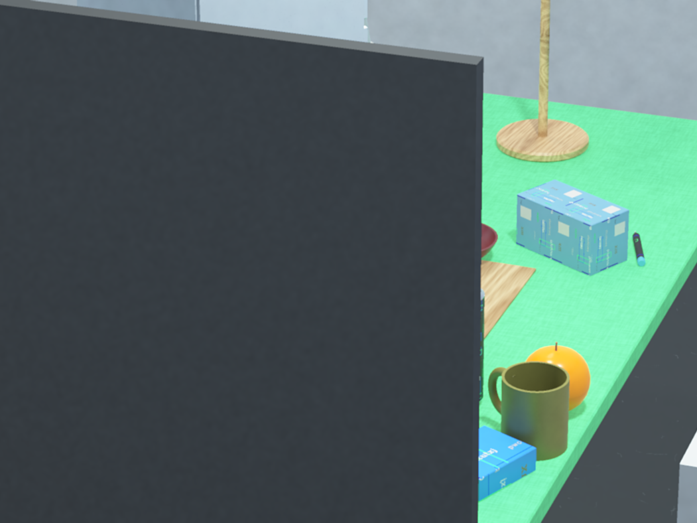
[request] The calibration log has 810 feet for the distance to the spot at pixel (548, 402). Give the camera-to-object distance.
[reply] That 810 feet doesn't fit this picture. I'd estimate 9.5 feet.
